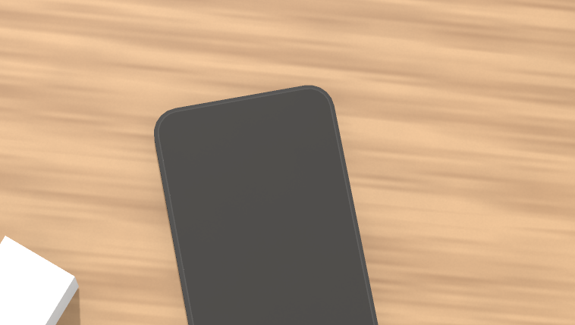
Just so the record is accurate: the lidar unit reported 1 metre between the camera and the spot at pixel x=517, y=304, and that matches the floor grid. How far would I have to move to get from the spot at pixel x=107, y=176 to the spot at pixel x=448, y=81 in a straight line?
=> 0.182 metres
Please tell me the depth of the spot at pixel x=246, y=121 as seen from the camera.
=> 0.998 metres
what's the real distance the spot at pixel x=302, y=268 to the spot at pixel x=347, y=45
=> 0.12 metres
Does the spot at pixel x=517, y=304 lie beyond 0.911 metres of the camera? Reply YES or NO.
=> YES
